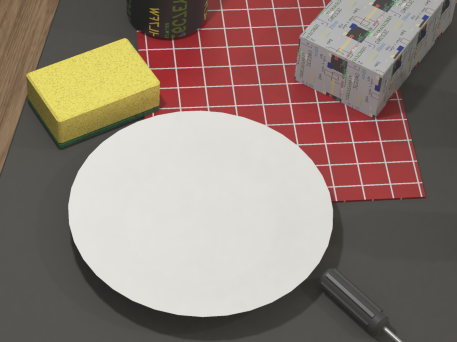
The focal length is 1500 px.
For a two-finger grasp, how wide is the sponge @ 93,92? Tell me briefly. 0.08 meters, roughly.
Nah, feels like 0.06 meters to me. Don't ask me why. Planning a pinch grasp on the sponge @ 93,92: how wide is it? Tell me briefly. About 0.08 meters.
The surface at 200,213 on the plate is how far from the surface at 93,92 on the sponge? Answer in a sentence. My estimate is 0.16 meters.
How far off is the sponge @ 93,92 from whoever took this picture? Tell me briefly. About 1.45 meters.
